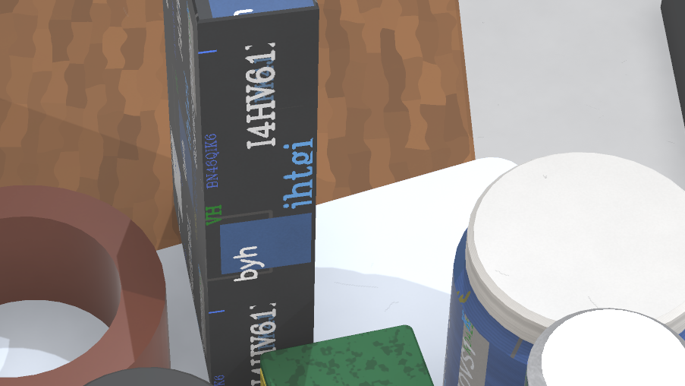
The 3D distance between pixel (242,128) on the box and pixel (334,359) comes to 11.9 cm.
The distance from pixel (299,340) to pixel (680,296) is 15.6 cm.
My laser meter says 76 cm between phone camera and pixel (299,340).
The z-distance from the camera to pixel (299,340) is 76 cm.
